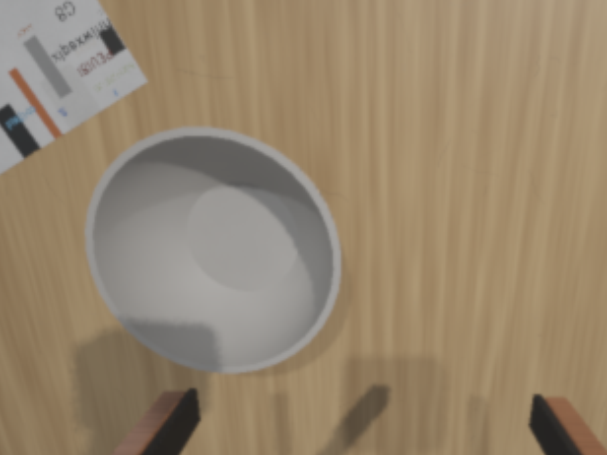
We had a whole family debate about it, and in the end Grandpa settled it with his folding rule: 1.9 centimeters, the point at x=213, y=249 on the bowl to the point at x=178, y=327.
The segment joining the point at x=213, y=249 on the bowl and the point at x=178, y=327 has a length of 1.9 centimeters.
